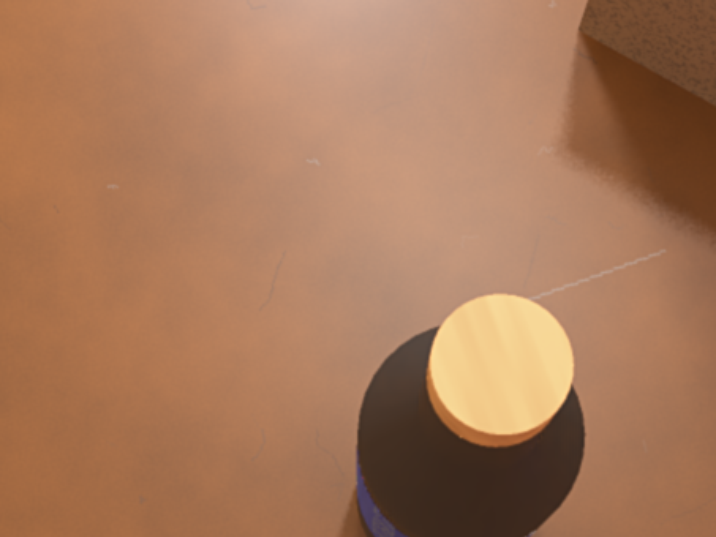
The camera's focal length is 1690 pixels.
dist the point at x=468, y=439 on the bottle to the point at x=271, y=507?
8.7 in
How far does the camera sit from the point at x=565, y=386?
13.9 in
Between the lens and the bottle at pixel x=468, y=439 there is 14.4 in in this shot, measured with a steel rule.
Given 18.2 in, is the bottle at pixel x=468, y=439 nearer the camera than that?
Yes
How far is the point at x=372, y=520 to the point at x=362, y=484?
1.5 in
